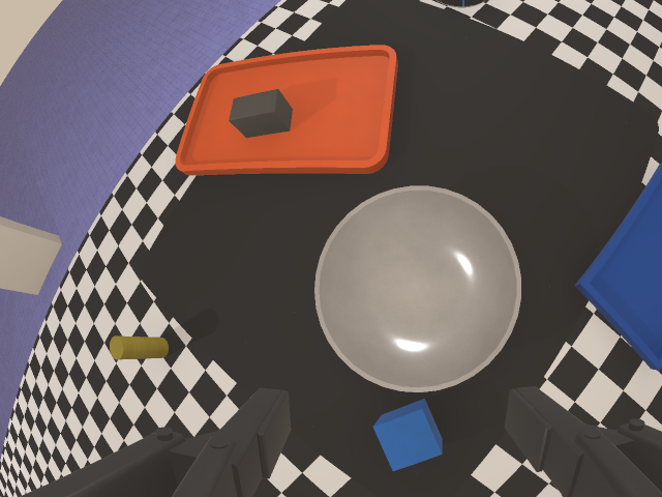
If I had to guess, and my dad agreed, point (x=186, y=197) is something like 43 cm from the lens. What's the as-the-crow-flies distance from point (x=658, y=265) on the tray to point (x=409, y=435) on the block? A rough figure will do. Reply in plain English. My estimate is 23 cm.
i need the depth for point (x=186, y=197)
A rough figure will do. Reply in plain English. I'd say 34 cm.
